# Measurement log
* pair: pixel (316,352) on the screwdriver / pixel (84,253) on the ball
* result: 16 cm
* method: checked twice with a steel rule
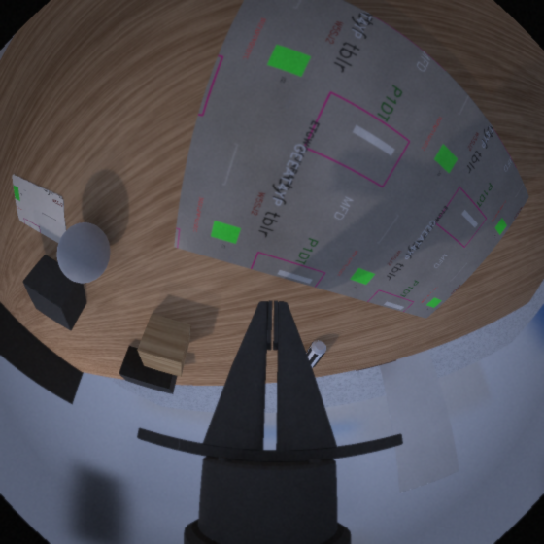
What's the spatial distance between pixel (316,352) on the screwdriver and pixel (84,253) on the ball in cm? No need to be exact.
No need to estimate: it's 16 cm.
